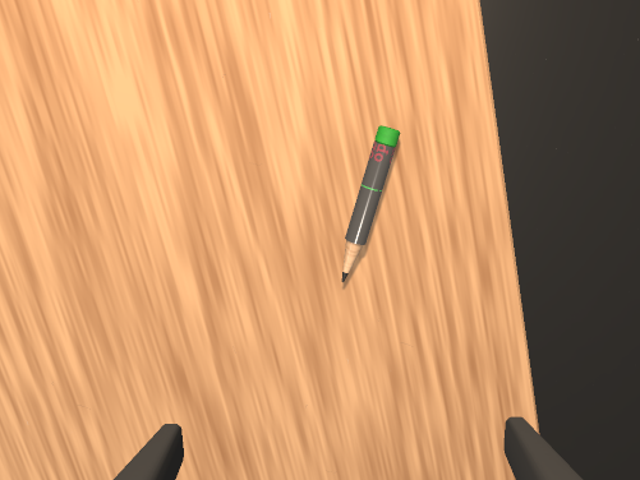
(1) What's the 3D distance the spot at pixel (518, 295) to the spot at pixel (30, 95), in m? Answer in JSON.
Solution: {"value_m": 0.329}
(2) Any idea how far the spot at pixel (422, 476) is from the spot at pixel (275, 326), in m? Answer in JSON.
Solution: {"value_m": 0.156}
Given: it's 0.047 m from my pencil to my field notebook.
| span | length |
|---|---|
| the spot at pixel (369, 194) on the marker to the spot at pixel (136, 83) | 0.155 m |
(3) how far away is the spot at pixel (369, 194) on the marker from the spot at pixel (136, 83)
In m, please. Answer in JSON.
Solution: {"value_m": 0.155}
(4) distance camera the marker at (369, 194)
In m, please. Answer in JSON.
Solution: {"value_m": 0.327}
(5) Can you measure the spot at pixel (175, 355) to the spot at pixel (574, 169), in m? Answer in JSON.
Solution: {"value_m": 0.949}
